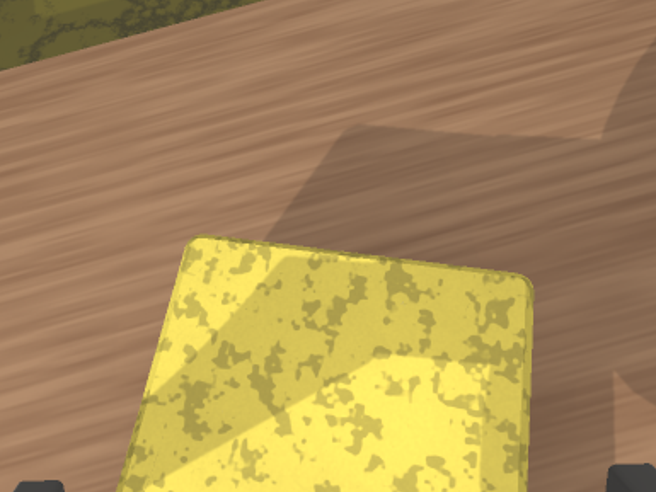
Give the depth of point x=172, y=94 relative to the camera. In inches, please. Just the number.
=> 8
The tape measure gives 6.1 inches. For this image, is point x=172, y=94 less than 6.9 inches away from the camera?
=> yep
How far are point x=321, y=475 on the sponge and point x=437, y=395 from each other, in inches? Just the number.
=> 0.8
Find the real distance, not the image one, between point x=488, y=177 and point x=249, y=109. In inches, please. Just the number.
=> 2.3
